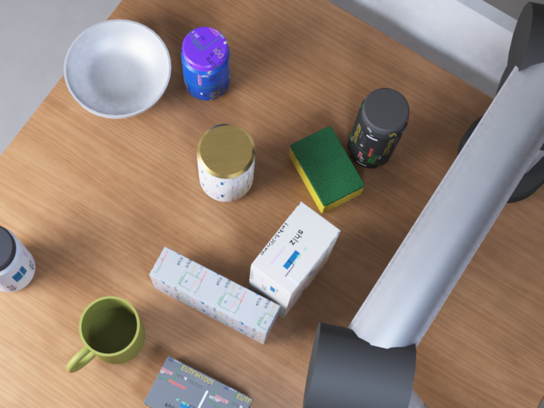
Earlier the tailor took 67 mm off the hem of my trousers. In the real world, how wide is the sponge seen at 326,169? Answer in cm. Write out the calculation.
Depth ≈ 126.0 cm
Endpoints: (304, 181), (348, 156)
Apparent span = √((348 - 304)² + (181 - 156)²) = 51 px
Focal length ≈ 930 px
Actual span = depth × apparent span / focal length = 126.0 × 51 / 930 = 6.9 cm
